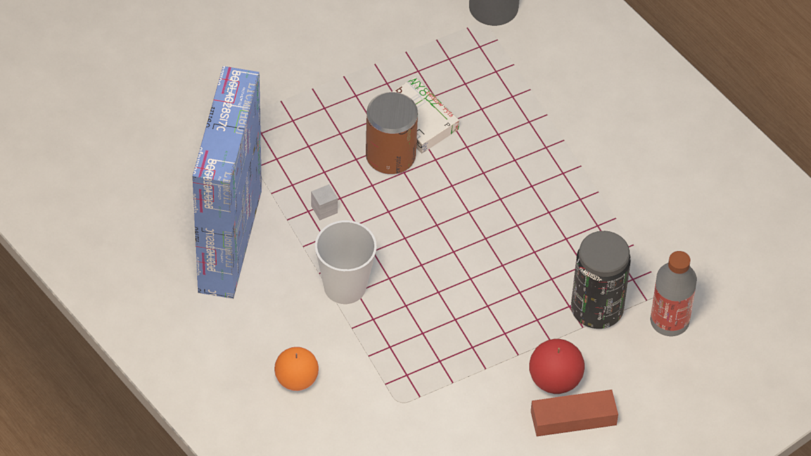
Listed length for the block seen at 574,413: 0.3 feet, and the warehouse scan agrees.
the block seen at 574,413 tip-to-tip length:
0.3 feet
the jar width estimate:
0.2 feet
